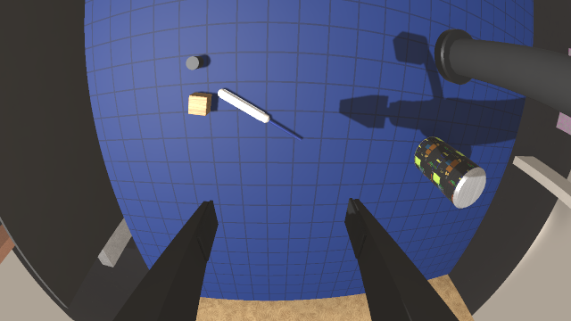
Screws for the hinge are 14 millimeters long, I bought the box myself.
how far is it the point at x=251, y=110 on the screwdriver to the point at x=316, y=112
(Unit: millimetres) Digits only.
90
